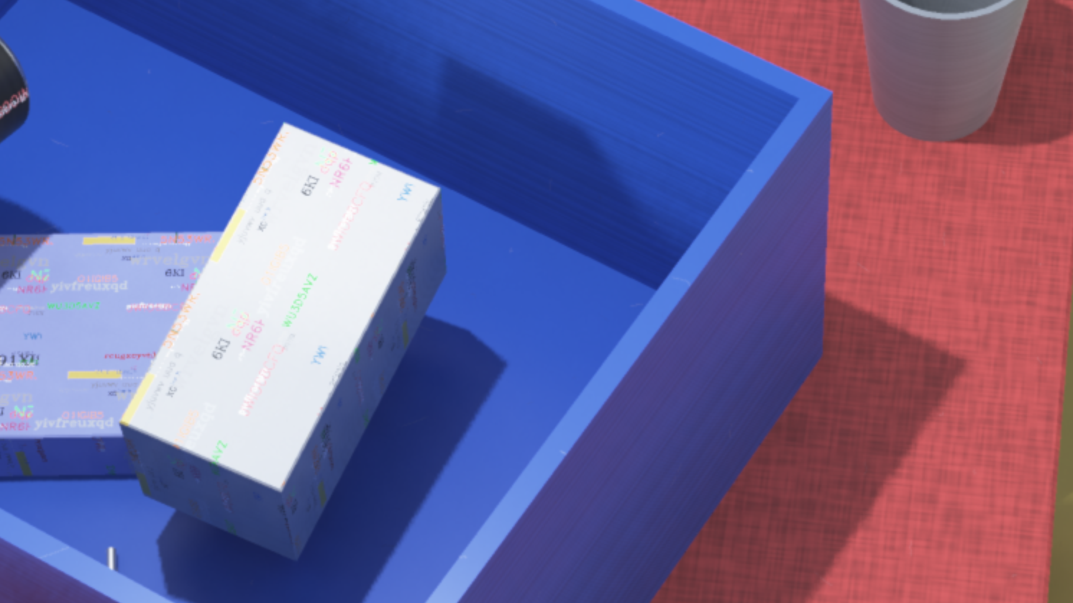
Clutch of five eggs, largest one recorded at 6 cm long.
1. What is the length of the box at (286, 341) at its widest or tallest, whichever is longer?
approx. 15.1 cm
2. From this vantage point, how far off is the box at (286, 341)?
approx. 112.2 cm
